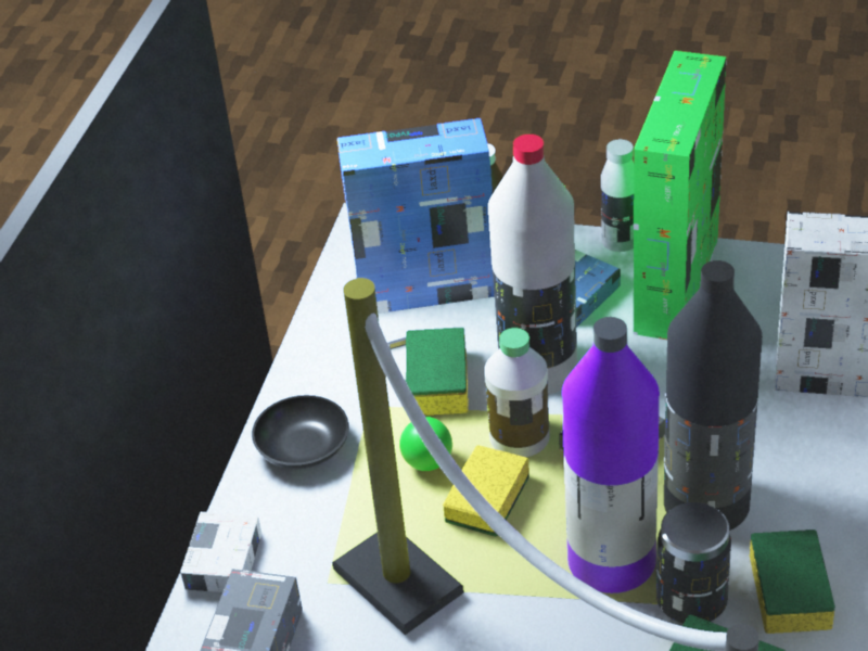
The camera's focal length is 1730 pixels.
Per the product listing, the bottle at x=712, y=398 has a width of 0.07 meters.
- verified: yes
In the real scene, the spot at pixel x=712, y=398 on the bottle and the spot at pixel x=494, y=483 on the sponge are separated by 0.22 meters, point to point.
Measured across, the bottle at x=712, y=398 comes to 0.07 meters.
